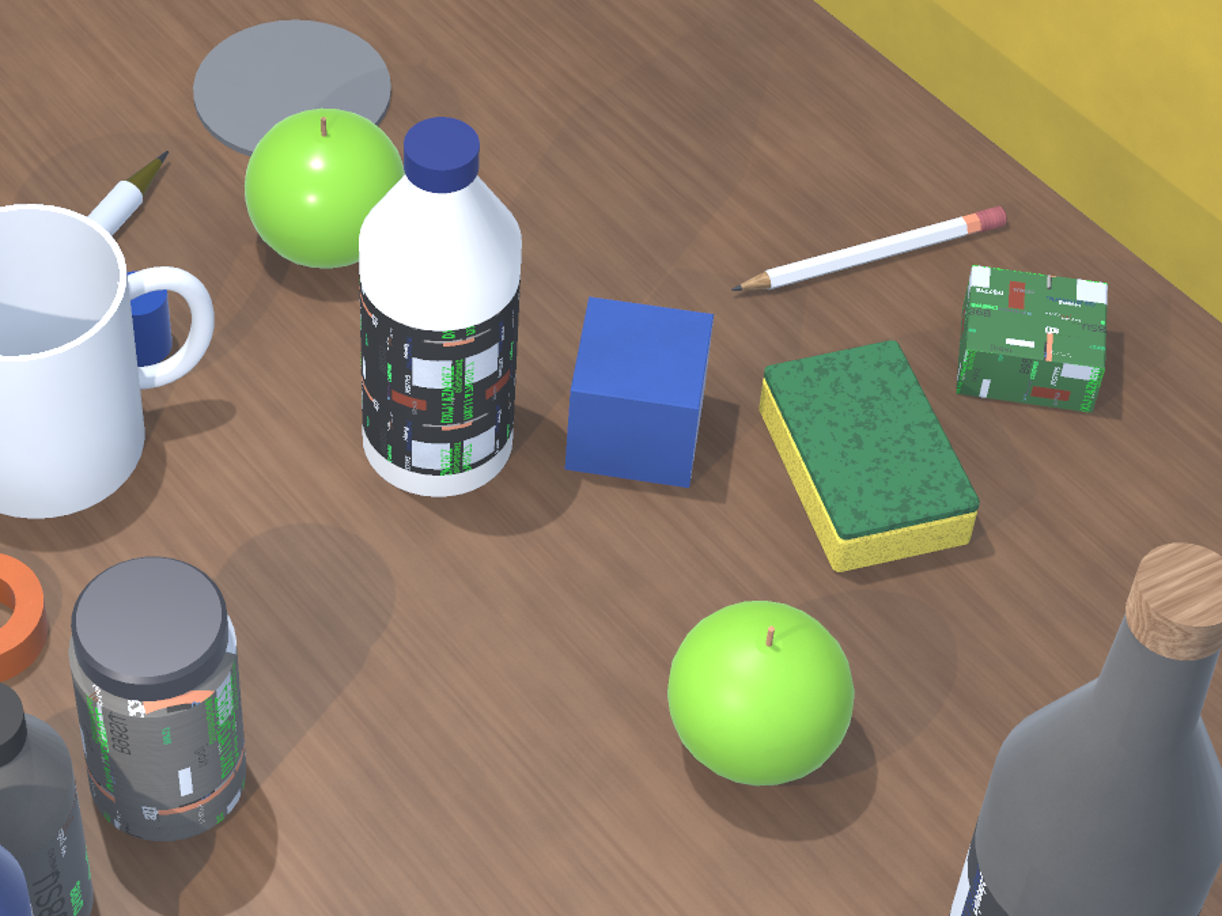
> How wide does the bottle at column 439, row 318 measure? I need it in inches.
The width of the bottle at column 439, row 318 is 2.6 in.
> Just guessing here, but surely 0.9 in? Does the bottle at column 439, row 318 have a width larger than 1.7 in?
yep
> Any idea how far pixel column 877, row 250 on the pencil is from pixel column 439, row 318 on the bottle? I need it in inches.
Measured in 3D, the distance from pixel column 877, row 250 on the pencil to pixel column 439, row 318 on the bottle is 10.7 in.
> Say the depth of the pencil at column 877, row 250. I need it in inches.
Seen from the camera, the pencil at column 877, row 250 lies at a depth of 50.4 in.
